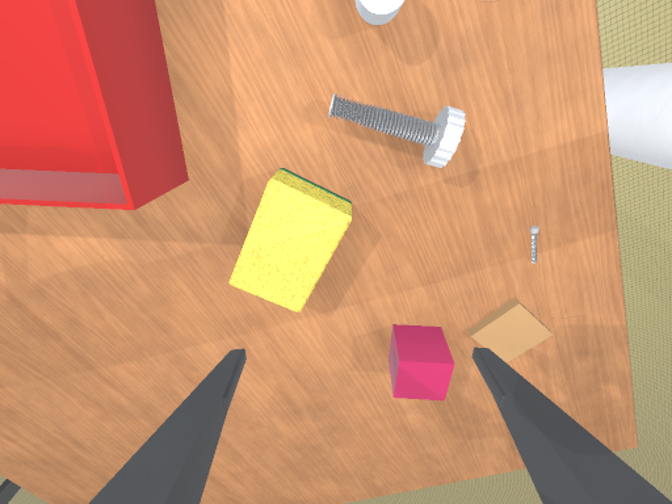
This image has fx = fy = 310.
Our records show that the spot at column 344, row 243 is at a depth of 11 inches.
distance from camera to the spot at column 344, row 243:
11 inches
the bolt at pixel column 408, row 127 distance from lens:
8.2 inches
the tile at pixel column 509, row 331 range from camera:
12 inches
